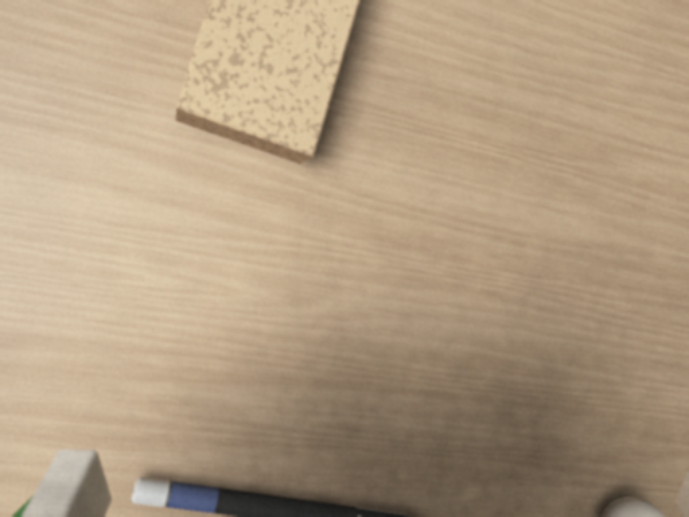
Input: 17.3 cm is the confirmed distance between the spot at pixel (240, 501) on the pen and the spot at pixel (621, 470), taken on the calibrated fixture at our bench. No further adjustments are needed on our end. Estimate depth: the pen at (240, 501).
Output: About 20.3 cm.
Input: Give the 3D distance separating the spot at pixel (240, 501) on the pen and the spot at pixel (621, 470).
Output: 17.3 cm.
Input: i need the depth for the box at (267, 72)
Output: About 18.4 cm.
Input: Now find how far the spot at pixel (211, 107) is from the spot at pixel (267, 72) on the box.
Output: About 2.1 cm.
